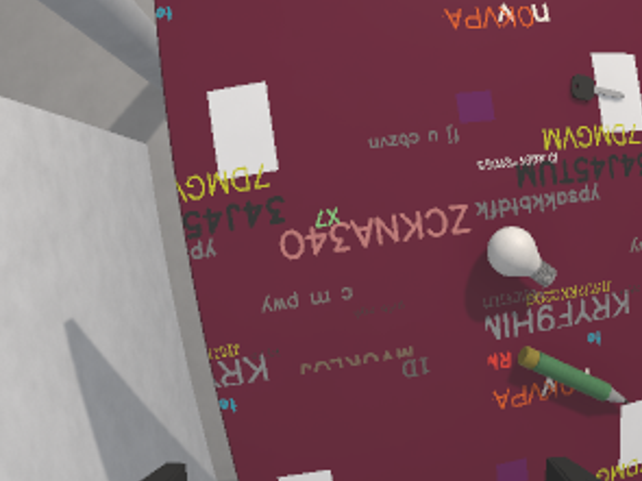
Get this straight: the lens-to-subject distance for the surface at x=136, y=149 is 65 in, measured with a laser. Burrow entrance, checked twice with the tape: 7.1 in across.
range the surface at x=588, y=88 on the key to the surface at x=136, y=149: 54.8 in
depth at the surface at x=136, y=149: 65 in
